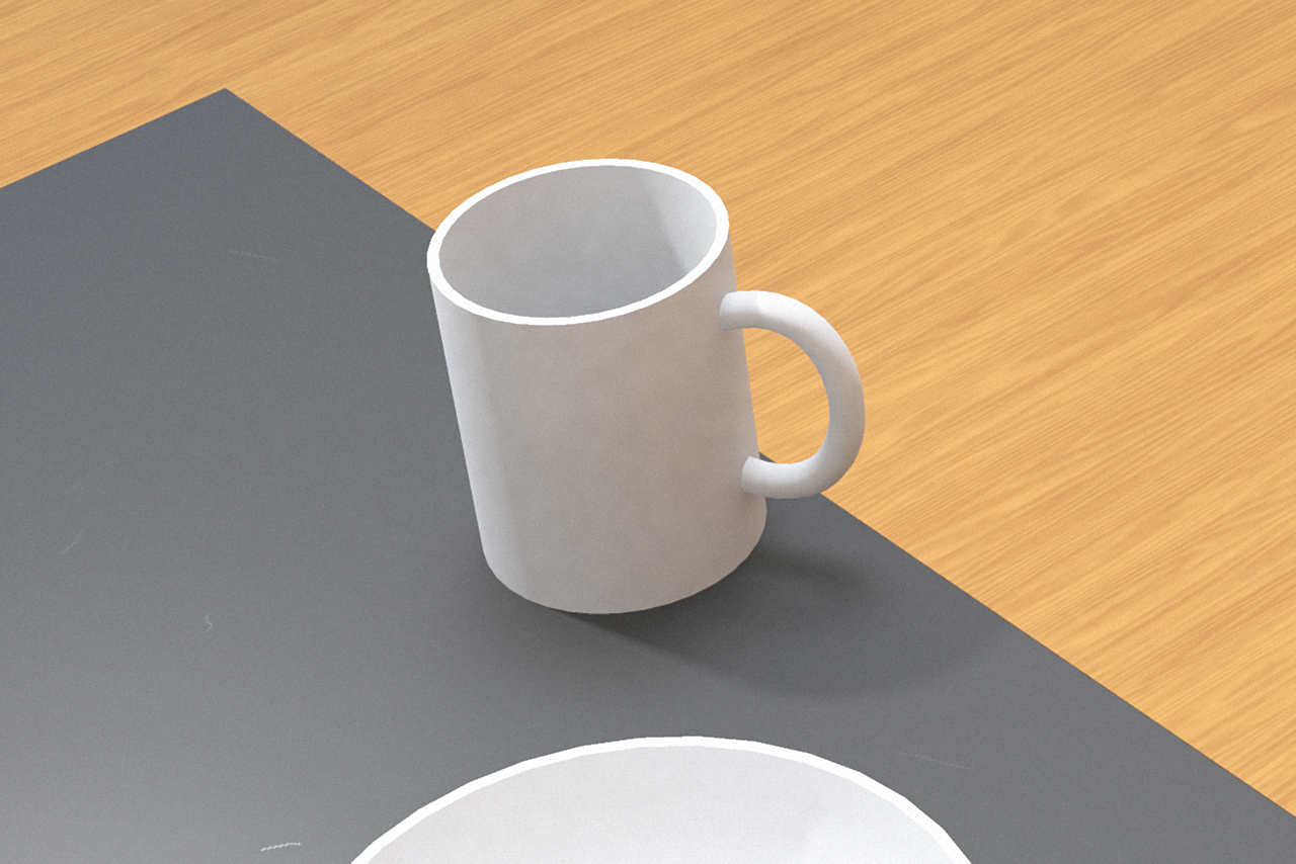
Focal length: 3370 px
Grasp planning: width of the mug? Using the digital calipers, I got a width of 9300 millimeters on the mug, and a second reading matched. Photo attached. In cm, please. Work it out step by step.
9300 millimeters can't be right, so I'll go by the picture.
Distance ≈ 91.1 cm
Edges: (456, 415), (842, 339)
Span in pixels = √((842 − 456)² + (415 − 339)²) = 393 px
True span = distance × span in pixels / focal length = 91.1 × 393 / 3370 = 10.6 cm
